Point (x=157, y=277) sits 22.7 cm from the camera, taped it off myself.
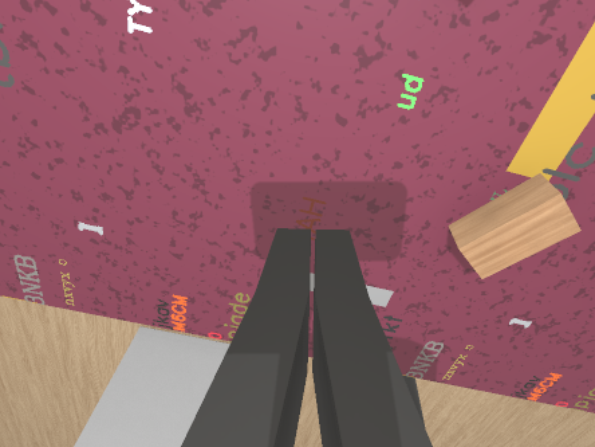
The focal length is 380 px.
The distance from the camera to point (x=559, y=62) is 14.6 cm.
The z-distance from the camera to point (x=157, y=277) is 22.7 cm.
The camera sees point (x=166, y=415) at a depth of 125.5 cm.
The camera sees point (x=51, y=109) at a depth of 17.5 cm.
